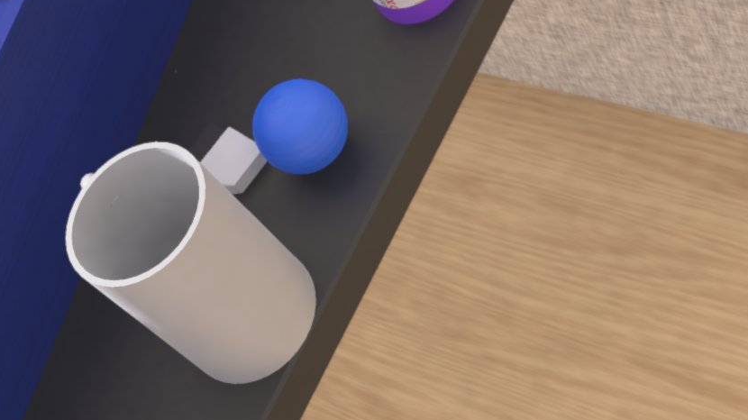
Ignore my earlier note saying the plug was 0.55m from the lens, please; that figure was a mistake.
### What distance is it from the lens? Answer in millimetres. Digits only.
760

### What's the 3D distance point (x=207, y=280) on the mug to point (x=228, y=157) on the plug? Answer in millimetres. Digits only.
141

